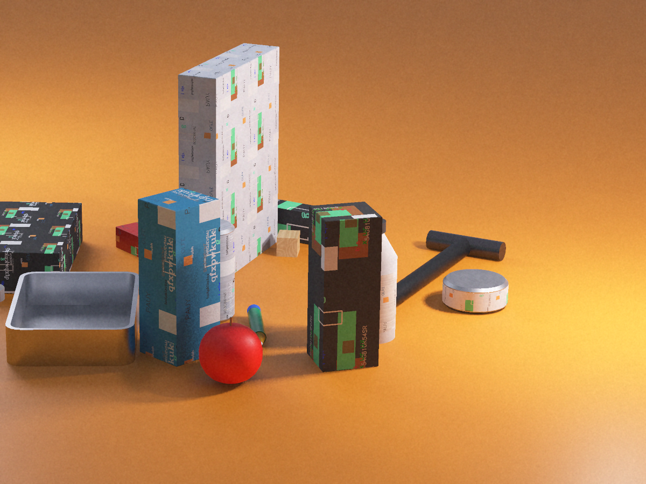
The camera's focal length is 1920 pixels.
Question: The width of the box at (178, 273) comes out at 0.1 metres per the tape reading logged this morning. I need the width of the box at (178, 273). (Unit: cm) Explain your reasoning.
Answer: True size = 10.0 cm (as stated)
So the width is 10.0 cm.
